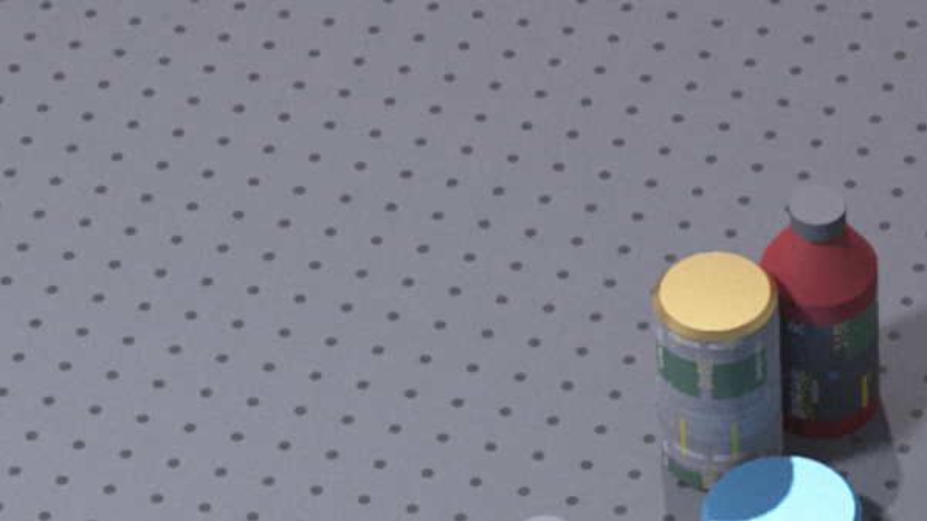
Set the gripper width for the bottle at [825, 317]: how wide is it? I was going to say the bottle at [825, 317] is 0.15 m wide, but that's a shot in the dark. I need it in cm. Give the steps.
Depth ~ 351.3 cm
Endpoints: (778, 317), (878, 304)
Size in pixels = sqrt((878 - 778)**2 + (317 - 304)**2) = 101 px
Focal length ~ 6630 px
Physical size = depth * size in pixels / focal length = 351.3 * 101 / 6630 = 5.4 cm
